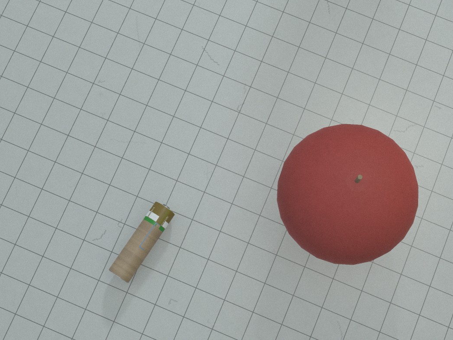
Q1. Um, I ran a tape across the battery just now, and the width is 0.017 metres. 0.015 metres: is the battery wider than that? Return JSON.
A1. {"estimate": true}

